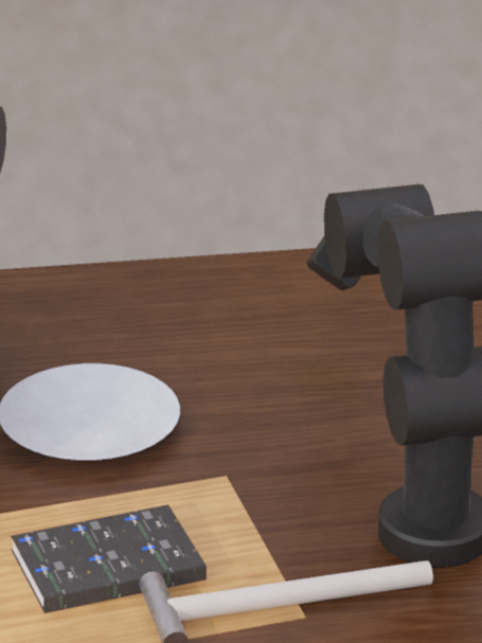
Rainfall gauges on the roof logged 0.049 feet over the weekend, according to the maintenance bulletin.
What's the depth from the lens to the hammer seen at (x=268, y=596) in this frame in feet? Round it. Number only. 10
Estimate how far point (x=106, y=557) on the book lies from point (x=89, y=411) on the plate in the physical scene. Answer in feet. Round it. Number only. 1
